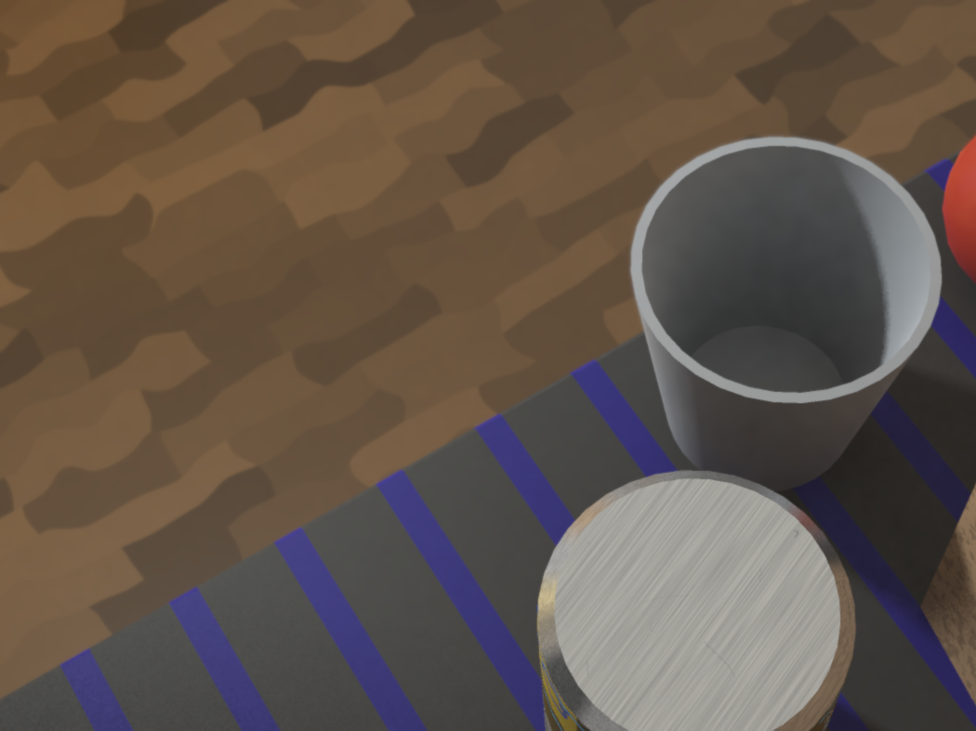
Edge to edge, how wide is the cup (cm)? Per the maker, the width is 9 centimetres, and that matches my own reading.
9 centimetres.
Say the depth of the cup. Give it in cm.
62 centimetres.
